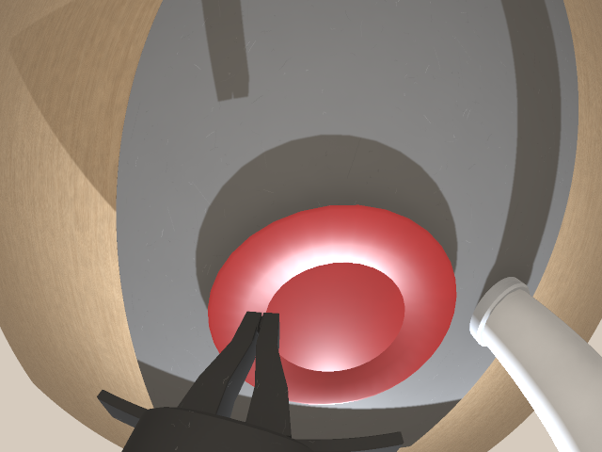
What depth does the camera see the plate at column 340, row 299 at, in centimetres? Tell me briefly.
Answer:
Roughly 19.8 cm from the viewpoint.
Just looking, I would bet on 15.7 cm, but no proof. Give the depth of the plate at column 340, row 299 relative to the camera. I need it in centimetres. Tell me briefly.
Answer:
Somewhere near 19.8 cm.
